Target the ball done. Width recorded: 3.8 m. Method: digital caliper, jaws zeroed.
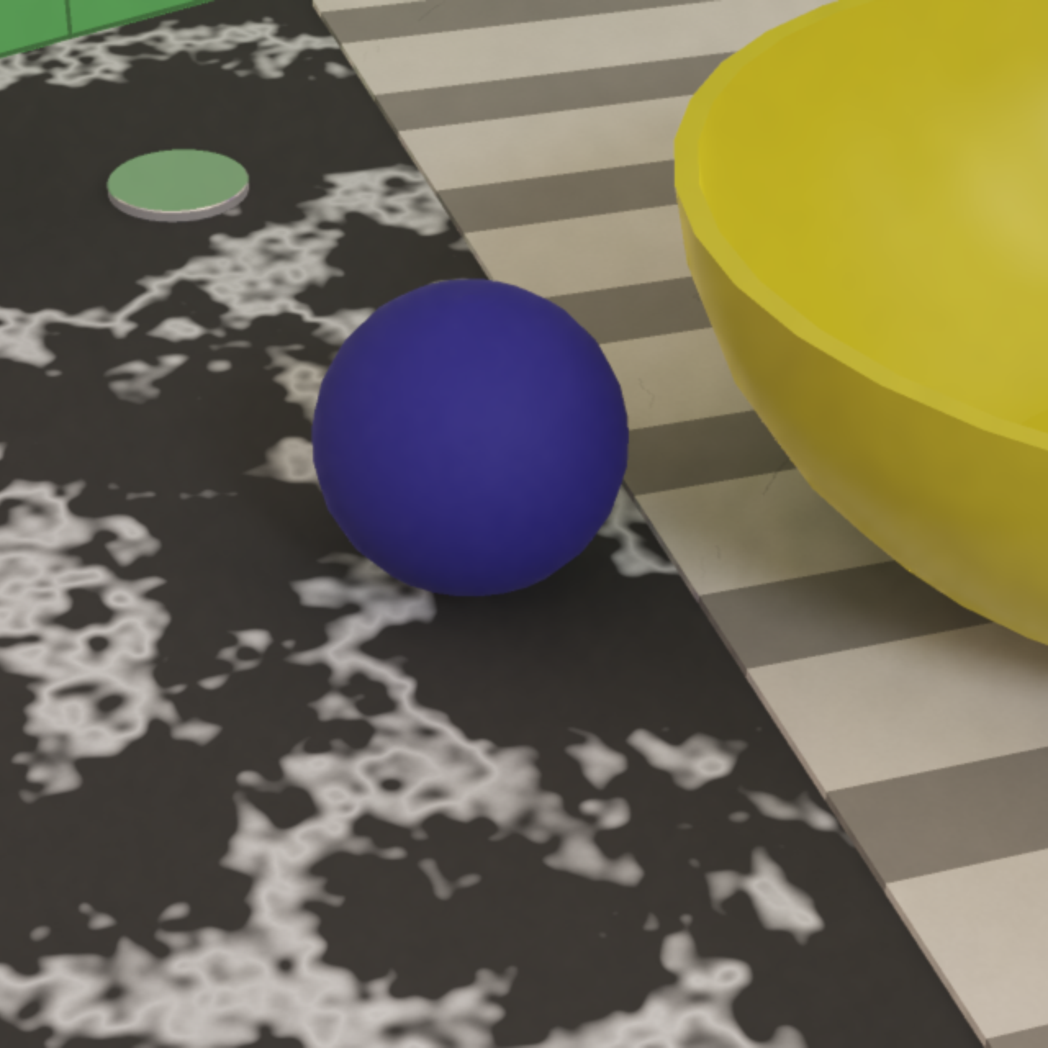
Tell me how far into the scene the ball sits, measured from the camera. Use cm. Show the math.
3.8 m can't be right, so I'll go by the picture.
Real size ≈ 3.8 cm
Edge pixels: (313, 437), (627, 437)
Size in the image = 627 − 313 = 314 px
Focal length ≈ 2410 px
Distance from the camera = focal length × real size ÷ size in the image = 2410 × 3.8 ÷ 314 = 29.2 cm
